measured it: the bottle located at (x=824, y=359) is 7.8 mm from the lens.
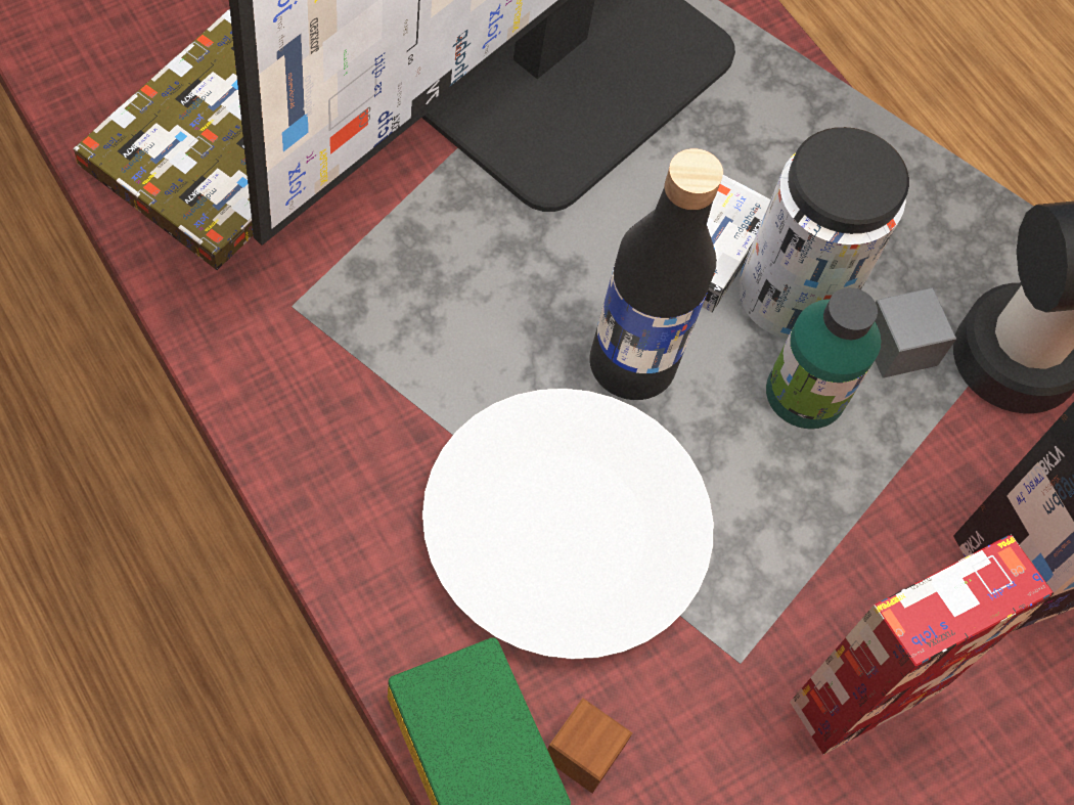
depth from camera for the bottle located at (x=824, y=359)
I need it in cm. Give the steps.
7.8 mm can't be right, so I'll go by the picture.
Actual span ≈ 5.3 cm
Endpoints: (789, 334), (862, 379)
Span in pixels = √((862 − 789)² + (379 − 334)²) = 86 px
Focal length ≈ 1630 px
Depth = focal length × actual span / span in pixels = 1630 × 5.3 / 86 = 100.5 cm
